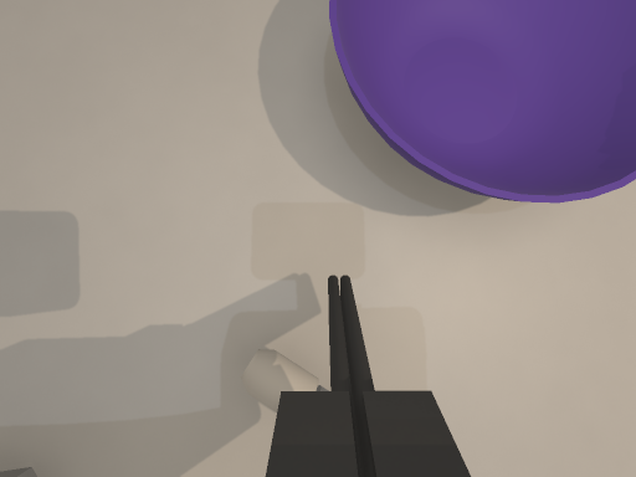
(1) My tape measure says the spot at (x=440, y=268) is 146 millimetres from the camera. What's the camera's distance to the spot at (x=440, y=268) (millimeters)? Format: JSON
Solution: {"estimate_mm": 146}
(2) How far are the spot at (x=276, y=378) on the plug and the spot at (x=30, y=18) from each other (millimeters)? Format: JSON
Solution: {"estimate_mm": 222}
